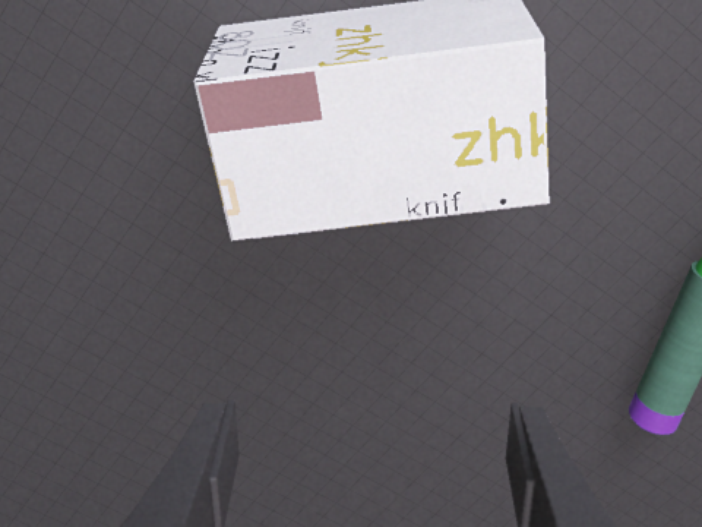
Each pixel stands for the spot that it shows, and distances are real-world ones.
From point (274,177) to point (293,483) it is 15.2cm.
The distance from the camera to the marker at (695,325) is 27.7cm.
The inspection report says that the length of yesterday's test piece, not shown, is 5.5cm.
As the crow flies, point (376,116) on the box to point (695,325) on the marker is 13.2cm.
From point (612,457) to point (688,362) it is 5.9cm.
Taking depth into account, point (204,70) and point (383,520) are 19.7cm apart.
